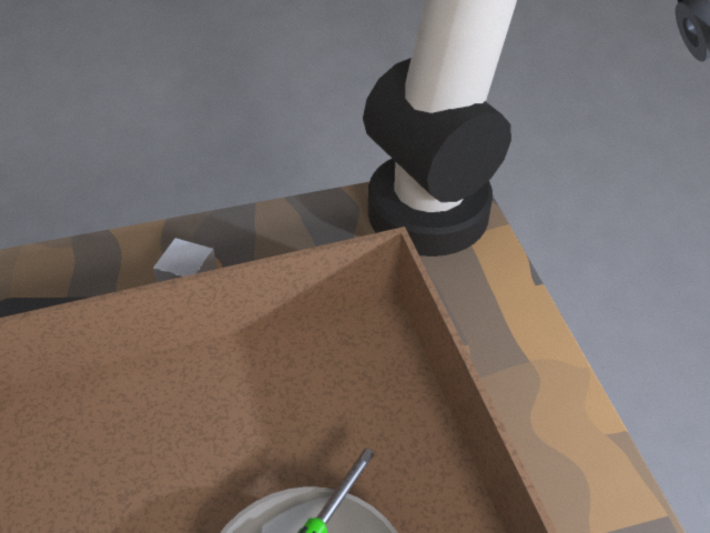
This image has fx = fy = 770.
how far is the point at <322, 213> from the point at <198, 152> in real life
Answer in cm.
131

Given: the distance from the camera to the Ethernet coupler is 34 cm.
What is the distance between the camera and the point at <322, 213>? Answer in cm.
70.8

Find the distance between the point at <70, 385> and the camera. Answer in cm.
58

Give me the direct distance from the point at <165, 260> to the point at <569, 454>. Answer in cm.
34.3

